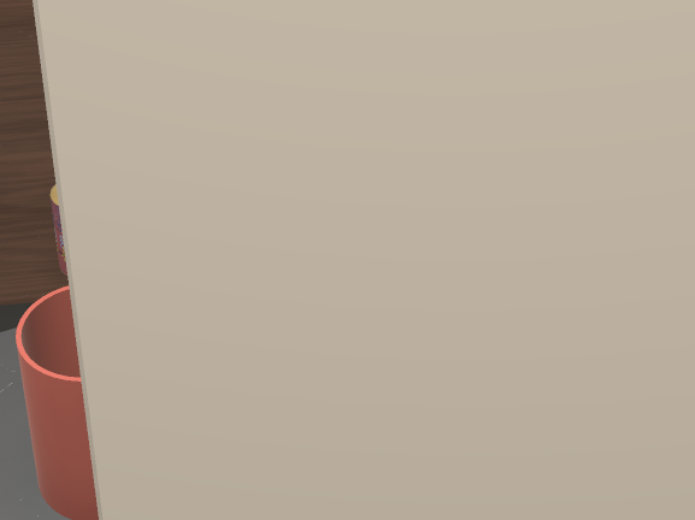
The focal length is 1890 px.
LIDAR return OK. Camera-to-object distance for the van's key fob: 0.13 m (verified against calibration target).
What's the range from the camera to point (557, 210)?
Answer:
0.53 m
